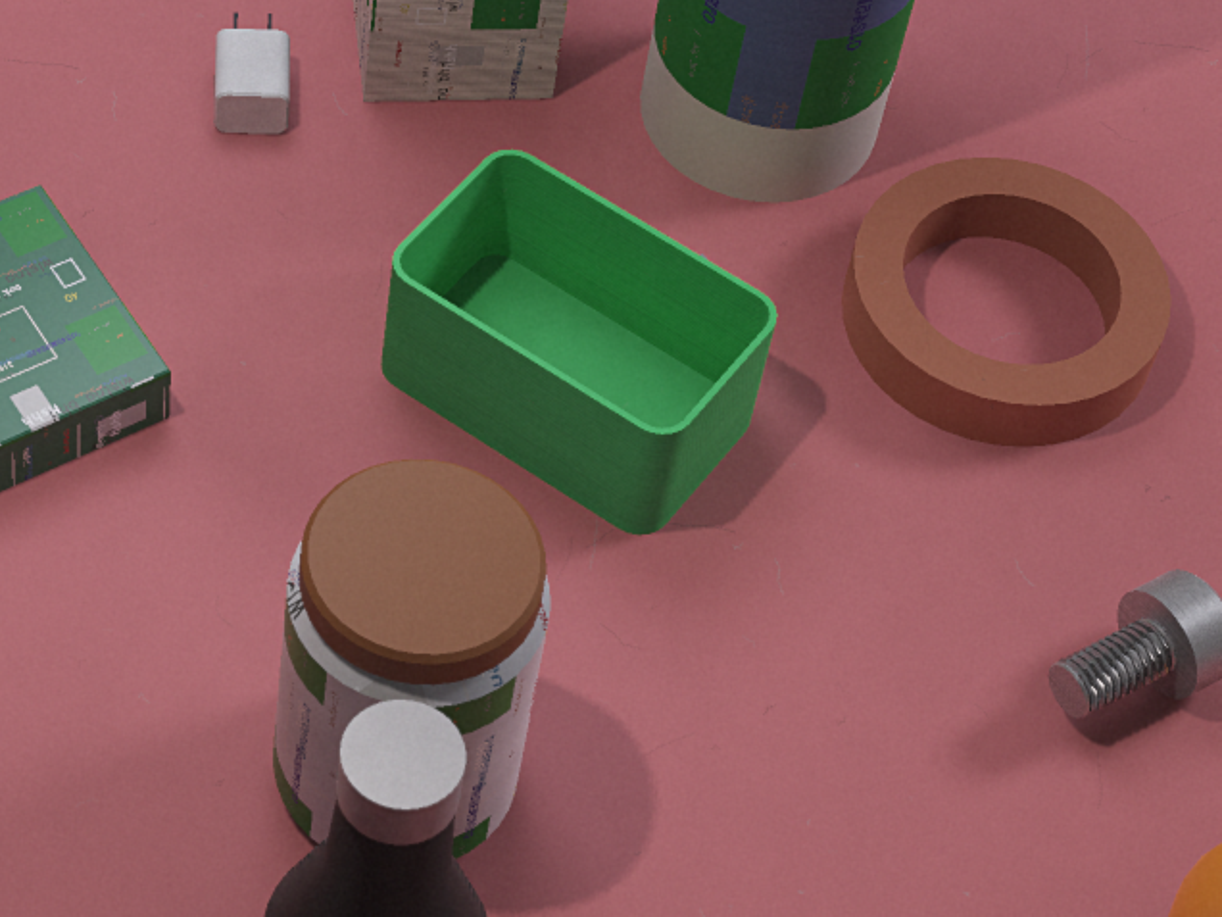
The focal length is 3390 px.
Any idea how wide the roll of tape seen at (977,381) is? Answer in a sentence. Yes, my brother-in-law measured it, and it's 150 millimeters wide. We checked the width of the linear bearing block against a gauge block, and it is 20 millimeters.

The roll of tape seen at (977,381) measures 150 millimeters across.

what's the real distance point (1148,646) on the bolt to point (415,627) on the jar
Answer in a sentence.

The segment joining point (1148,646) on the bolt and point (415,627) on the jar has a length of 369 millimeters.

